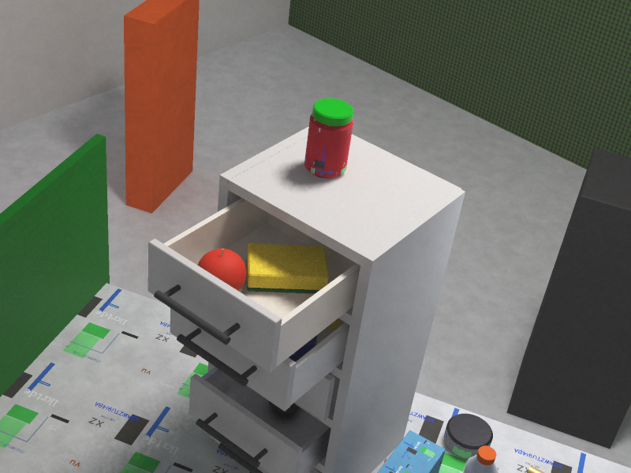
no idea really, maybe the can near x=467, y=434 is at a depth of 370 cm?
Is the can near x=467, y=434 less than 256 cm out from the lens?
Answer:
Yes
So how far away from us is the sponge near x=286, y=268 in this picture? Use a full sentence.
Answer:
The depth of the sponge near x=286, y=268 is 131 cm.
